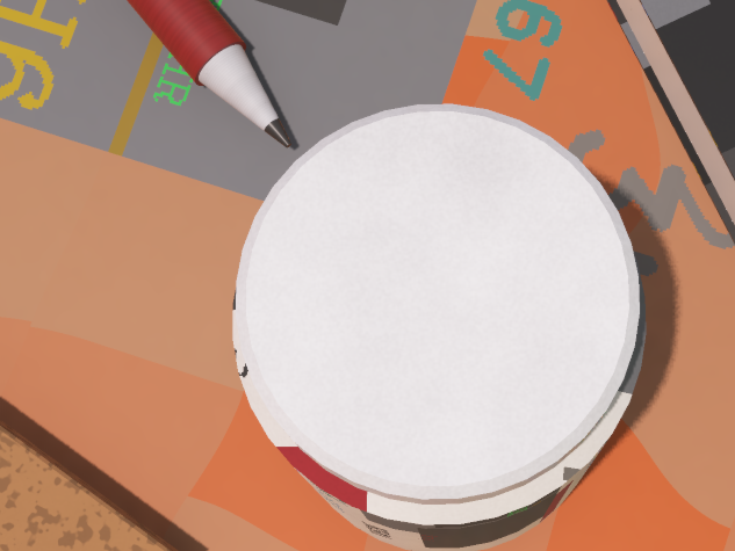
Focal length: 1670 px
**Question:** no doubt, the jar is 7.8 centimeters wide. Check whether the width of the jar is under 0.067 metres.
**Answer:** No.

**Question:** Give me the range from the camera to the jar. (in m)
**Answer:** Depth: 0.298 metres.

